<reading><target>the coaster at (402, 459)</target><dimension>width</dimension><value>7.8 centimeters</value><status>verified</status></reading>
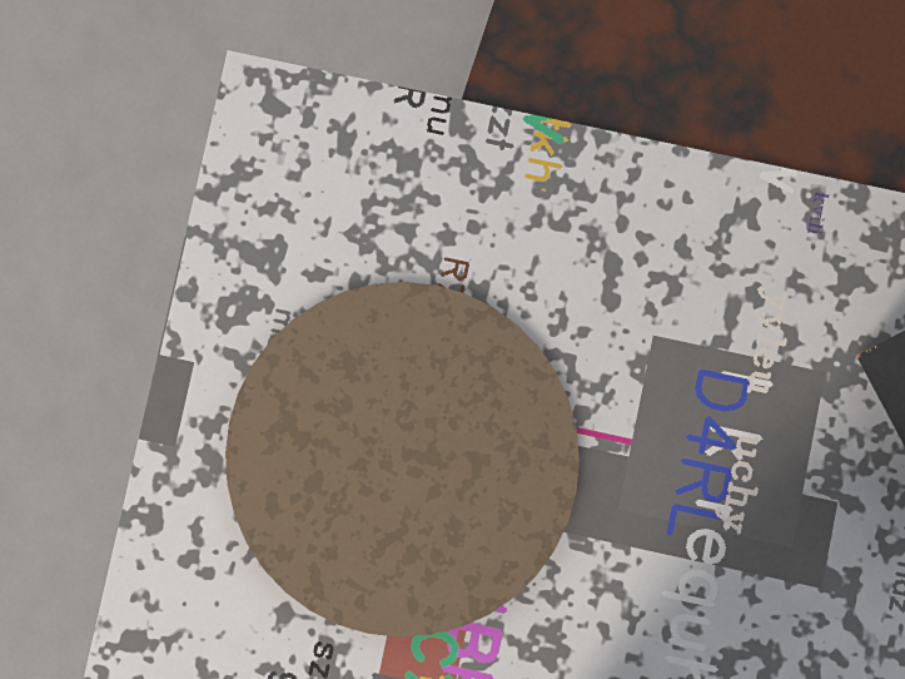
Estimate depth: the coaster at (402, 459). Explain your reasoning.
Physical span = 7.8 cm (your figure)
Opposite edges: (244, 380), (559, 538)
Span in pixels = √((559 - 244)² + (538 - 380)²) = 352 px
Focal length ≈ 2600 px
Distance from the camera = focal length × physical span / span in pixels = 2600 × 7.8 / 352 = 57.6 cm
